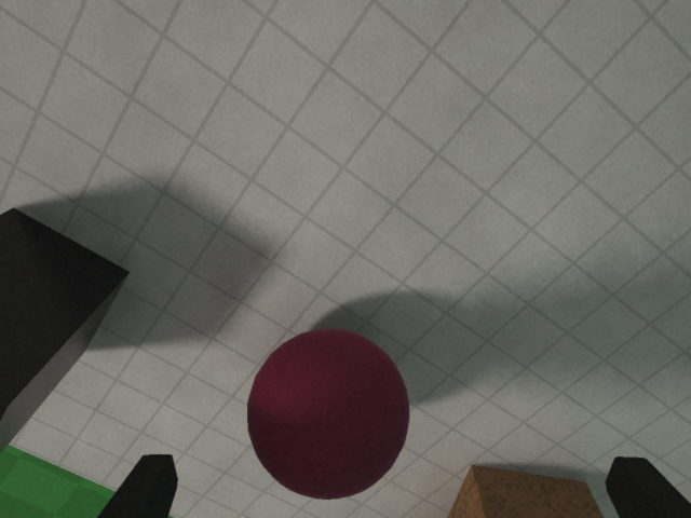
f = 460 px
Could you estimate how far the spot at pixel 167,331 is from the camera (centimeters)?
13.9
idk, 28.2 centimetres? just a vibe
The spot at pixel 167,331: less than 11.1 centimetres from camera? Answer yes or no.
No.
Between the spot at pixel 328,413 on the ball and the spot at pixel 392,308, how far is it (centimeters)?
4.1
